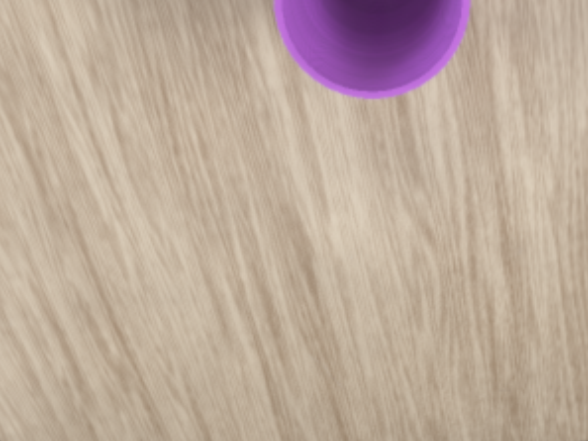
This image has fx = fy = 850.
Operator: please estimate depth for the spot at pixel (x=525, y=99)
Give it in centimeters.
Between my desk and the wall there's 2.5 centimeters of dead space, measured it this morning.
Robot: 44.5 cm
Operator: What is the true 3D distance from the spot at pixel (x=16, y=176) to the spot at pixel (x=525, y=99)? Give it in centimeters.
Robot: 28.9 cm
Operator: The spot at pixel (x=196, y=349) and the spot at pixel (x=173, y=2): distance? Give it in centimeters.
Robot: 22 cm
